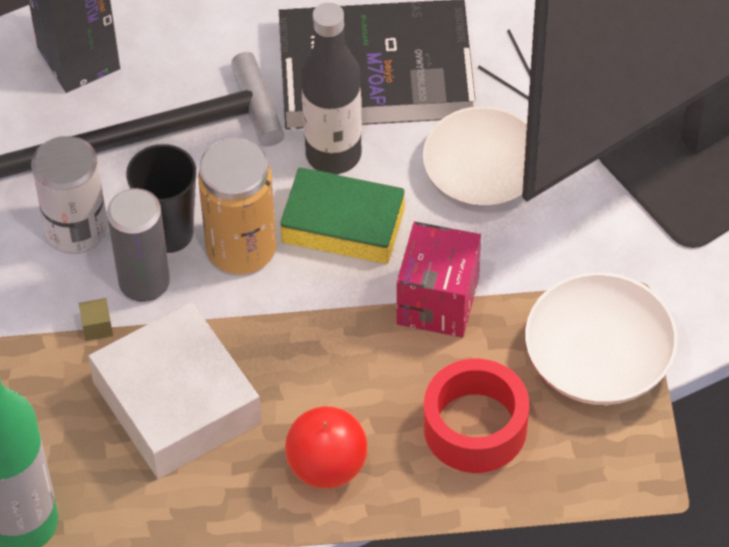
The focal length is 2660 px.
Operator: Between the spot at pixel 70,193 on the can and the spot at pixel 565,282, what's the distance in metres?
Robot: ~0.5m.
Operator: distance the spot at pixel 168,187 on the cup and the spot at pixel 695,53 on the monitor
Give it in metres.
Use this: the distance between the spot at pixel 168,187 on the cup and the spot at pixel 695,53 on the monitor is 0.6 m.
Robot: 0.6m.
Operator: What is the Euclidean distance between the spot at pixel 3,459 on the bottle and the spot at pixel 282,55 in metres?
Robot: ~0.69m.
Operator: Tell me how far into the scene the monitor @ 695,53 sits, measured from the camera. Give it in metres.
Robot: ~2.81m.
